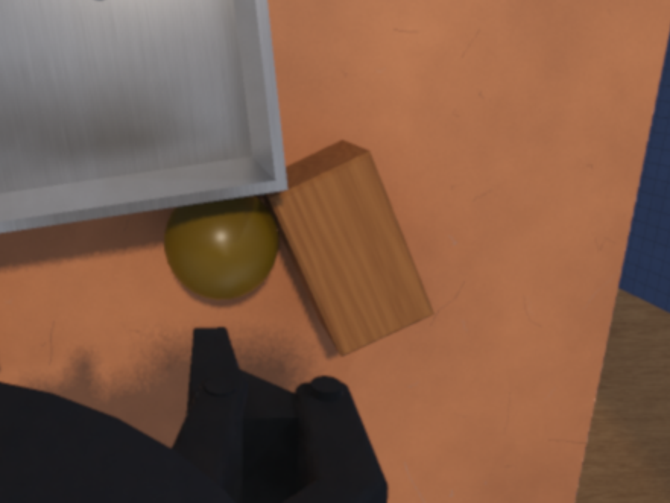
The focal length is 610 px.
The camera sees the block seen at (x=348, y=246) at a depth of 20.6 centimeters.
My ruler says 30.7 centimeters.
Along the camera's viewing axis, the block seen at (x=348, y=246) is 30.7 centimeters out.
